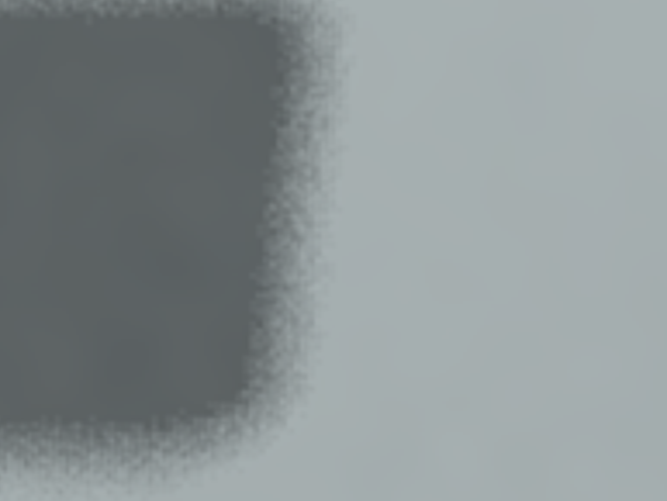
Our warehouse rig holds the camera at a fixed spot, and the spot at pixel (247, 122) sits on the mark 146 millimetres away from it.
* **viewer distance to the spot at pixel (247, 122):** 146 millimetres
